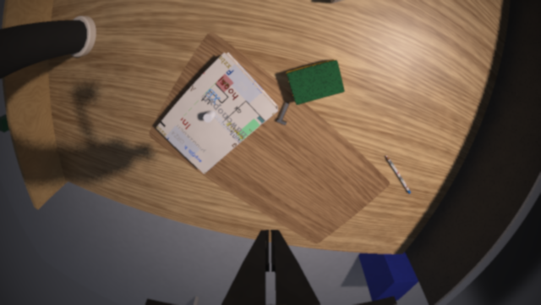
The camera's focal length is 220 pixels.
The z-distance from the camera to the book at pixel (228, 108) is 35.9 centimetres.
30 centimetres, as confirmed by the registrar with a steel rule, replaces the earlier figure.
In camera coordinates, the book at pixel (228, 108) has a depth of 30 centimetres.
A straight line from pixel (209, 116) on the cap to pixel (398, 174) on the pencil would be 33.8 centimetres long.
